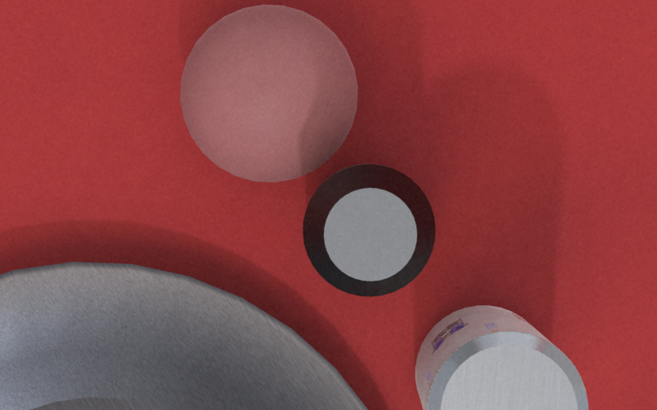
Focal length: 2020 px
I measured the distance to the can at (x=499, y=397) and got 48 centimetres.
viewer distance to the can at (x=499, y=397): 48 centimetres
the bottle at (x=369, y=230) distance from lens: 47.3 centimetres
